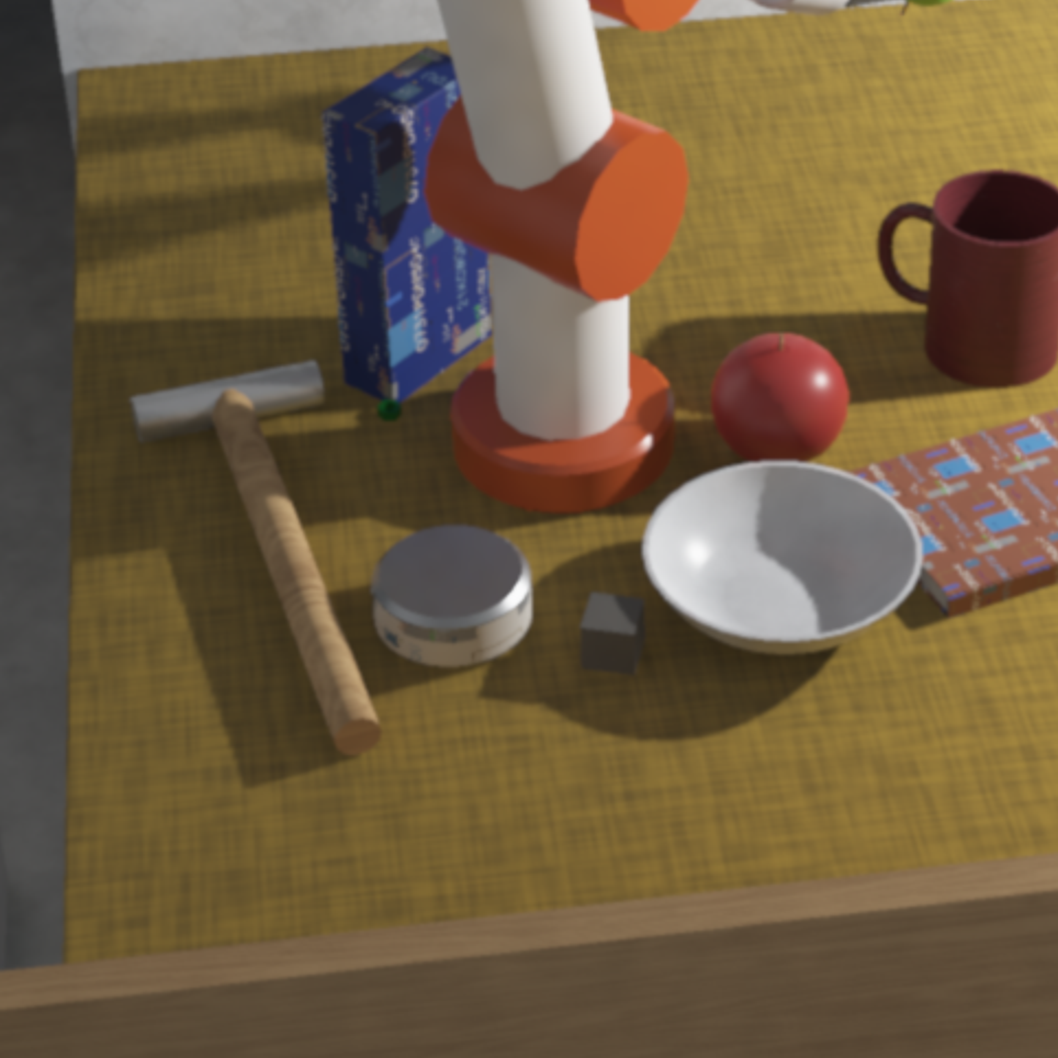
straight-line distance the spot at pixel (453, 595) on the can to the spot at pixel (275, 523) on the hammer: 0.13 m.
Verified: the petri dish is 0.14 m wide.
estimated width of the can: 0.08 m.
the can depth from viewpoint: 1.56 m.
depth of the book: 1.64 m.
